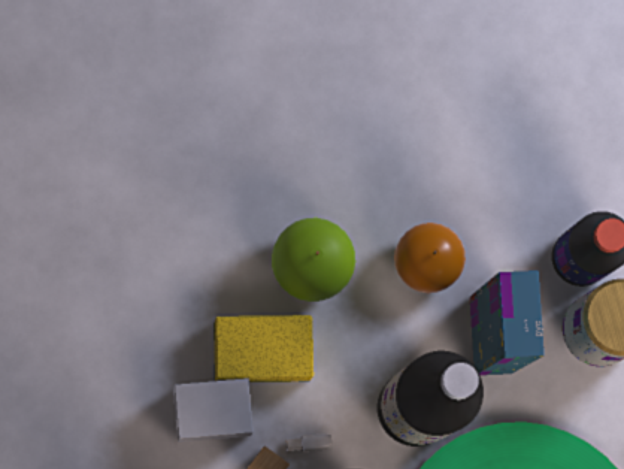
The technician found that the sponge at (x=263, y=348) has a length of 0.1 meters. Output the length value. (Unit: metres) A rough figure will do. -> 0.1 meters
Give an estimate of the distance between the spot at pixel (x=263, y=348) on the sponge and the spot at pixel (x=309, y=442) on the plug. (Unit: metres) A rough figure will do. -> 0.1 meters
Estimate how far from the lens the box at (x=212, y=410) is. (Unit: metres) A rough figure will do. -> 2.3 meters
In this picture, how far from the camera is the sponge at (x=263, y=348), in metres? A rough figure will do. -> 2.3 meters
